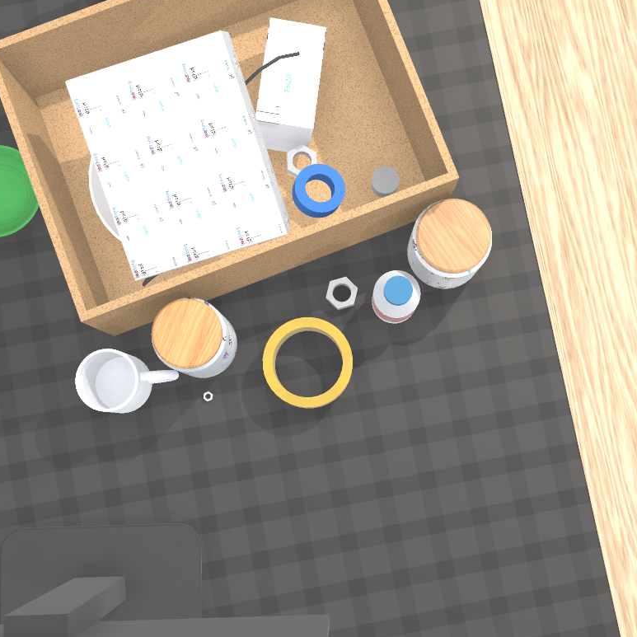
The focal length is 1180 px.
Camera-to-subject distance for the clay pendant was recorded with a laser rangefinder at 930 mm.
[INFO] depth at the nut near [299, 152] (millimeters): 1282
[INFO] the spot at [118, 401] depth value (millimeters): 1316
